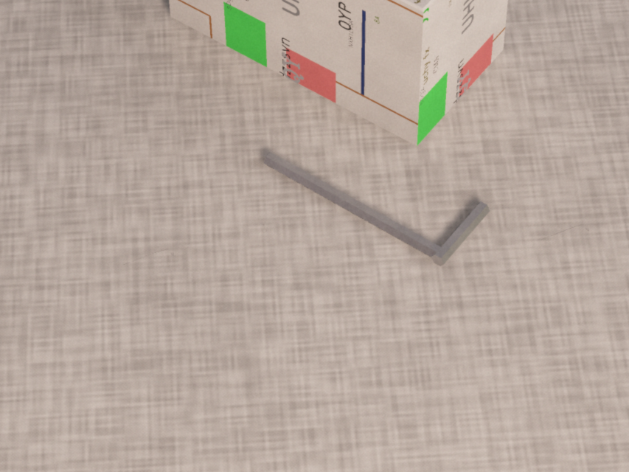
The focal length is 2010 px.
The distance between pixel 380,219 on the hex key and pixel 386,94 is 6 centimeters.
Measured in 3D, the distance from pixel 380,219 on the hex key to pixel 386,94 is 6 centimeters.
